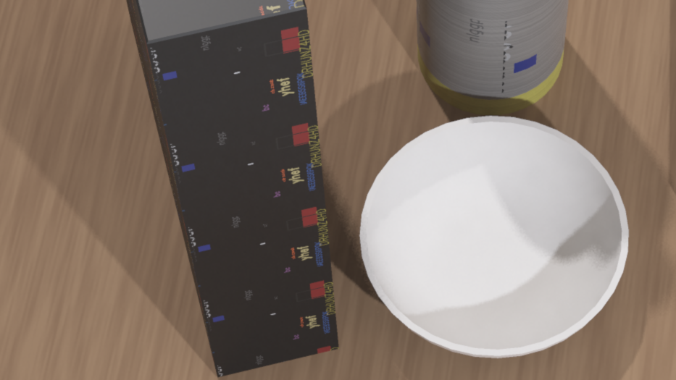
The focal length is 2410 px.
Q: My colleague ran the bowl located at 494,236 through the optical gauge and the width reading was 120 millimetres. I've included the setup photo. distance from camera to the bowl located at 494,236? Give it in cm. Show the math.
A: True size ≈ 12.0 cm (from the question)
Endpoints: (405, 146), (583, 325)
Apparent size = sqrt((583 - 405)^2 + (325 - 146)^2) = 252 px
Depth = focal length * true size / apparent size = 2410 * 12.0 / 252 = 114.8 cm
